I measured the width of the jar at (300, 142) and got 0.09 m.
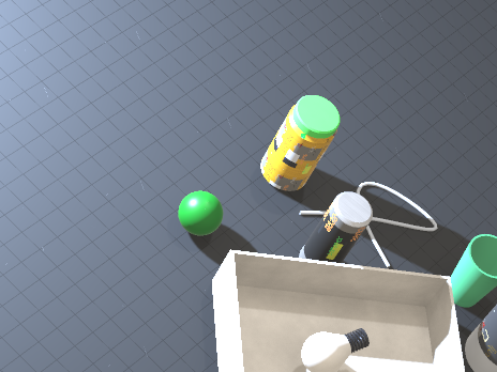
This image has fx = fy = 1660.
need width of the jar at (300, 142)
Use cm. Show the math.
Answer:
Real size = 9.0 cm, as given
No estimate is needed, so the answer is 9.0 cm.
